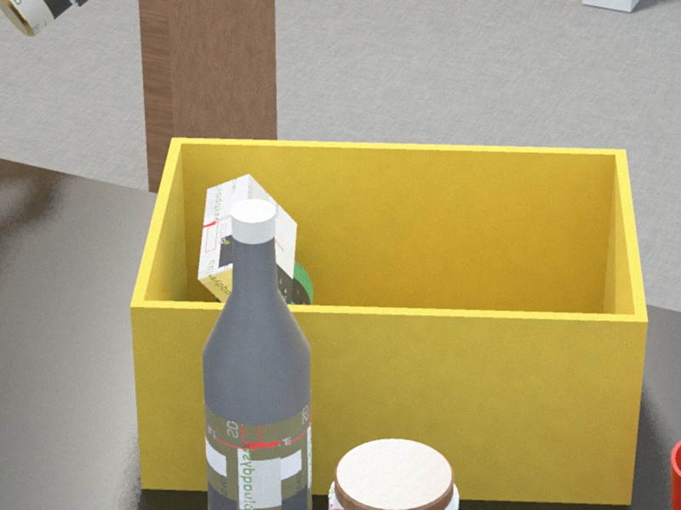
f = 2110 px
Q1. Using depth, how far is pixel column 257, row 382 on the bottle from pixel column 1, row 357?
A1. 42cm

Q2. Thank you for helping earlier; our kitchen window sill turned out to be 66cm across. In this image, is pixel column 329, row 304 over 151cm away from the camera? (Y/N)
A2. Y

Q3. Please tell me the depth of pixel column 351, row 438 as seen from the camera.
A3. 161cm

